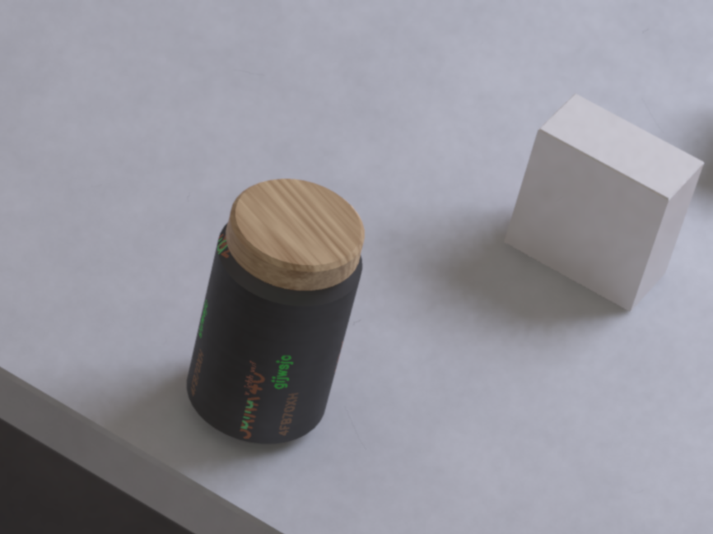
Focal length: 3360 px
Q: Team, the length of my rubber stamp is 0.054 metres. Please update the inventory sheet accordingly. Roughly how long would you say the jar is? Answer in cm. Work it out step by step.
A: Distance ≈ 148.6 cm
Edges: (243, 440), (308, 182)
Span in the image = √((308 − 243)² + (440 − 182)²) = 266 px
Physical span = distance × span in the image ÷ focal length = 148.6 × 266 ÷ 3360 = 11.8 cm
